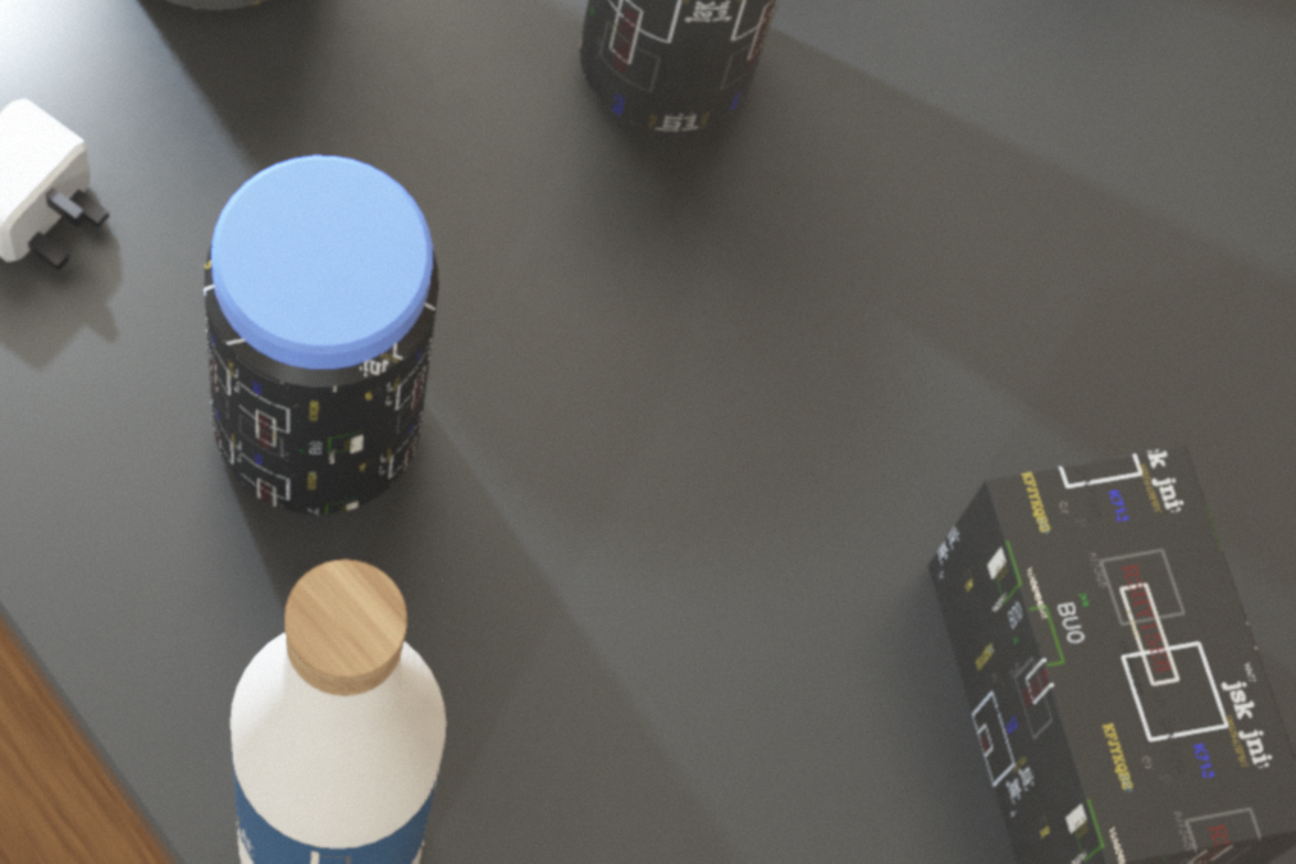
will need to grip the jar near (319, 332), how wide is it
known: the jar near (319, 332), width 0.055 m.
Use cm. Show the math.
True size ≈ 5.5 cm (given)
Answer: 5.5 cm
